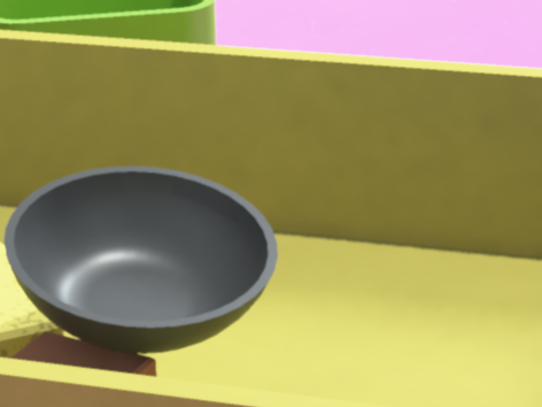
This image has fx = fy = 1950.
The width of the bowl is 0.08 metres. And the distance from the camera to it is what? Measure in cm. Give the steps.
Actual size = 8.0 cm (your figure)
Edge pixels: (8, 260), (276, 260)
Size in the image = 276 - 8 = 268 px
Depth = focal length * actual size / size in the image = 1950 * 8.0 / 268 = 58.2 cm
